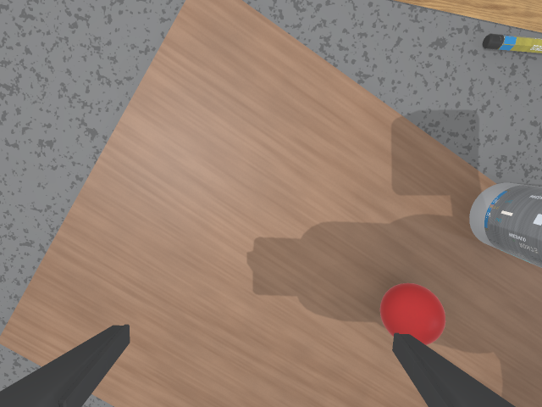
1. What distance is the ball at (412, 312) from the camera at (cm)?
18.1 cm
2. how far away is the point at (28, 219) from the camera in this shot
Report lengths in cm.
21.1 cm
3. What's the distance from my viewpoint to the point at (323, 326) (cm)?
22.1 cm
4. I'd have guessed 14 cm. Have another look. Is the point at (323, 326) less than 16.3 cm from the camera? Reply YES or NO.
NO
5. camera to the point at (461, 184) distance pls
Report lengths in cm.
20.3 cm
